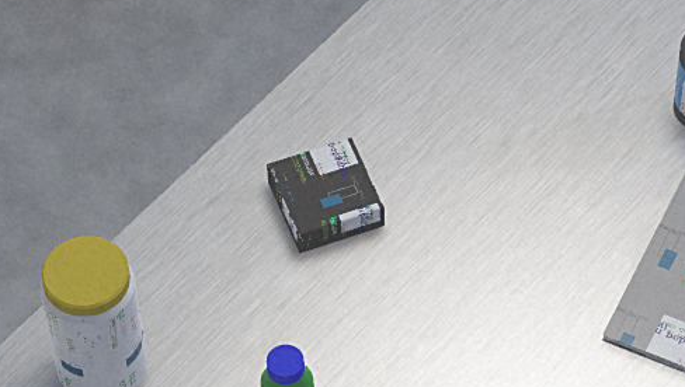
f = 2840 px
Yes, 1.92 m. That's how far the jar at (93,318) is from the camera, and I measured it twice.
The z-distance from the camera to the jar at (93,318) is 1.92 m.
